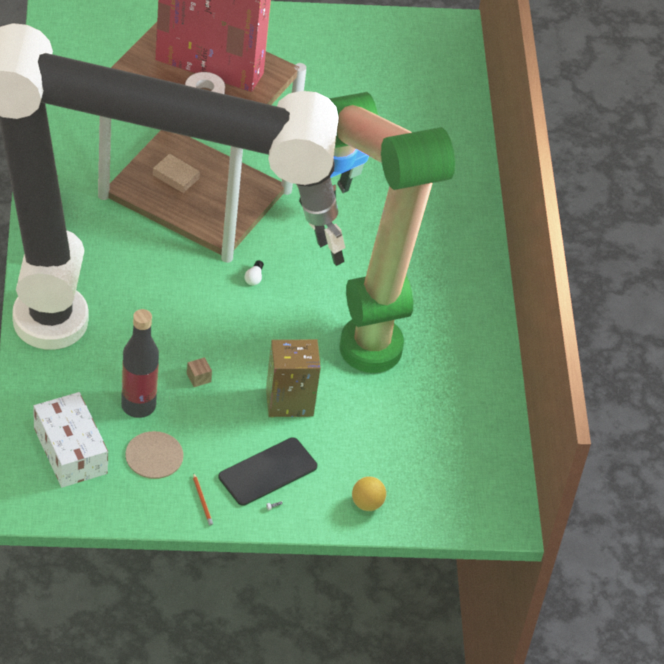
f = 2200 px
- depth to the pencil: 3.63 m.
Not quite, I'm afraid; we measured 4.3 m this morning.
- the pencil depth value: 4.3 m.
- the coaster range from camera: 4.37 m.
